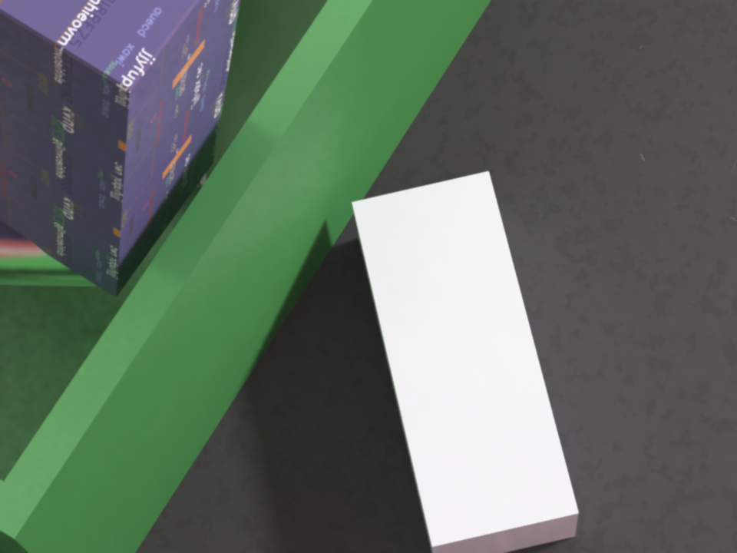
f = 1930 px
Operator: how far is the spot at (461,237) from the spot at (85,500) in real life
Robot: 16.7cm
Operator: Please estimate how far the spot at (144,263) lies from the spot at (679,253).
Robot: 20cm
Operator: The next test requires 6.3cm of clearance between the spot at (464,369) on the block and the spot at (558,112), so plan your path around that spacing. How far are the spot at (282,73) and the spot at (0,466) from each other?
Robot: 19cm
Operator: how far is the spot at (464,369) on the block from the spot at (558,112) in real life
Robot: 12.4cm
